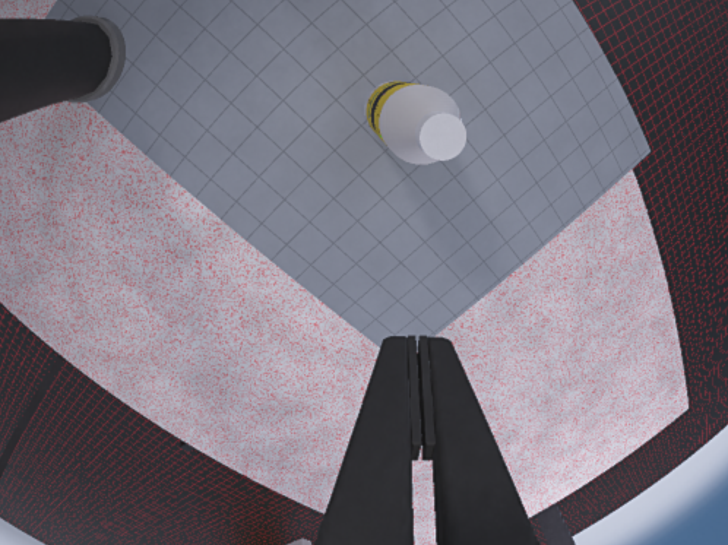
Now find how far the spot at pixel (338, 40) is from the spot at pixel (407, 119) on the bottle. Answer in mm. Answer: roughly 157 mm
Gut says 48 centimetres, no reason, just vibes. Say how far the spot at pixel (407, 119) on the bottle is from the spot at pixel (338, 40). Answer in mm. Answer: roughly 157 mm
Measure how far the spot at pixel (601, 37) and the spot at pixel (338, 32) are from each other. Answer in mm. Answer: roughly 1373 mm
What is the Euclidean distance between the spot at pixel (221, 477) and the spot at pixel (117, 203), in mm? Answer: roughly 2116 mm
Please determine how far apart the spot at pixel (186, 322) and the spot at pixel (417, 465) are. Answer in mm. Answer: roughly 462 mm
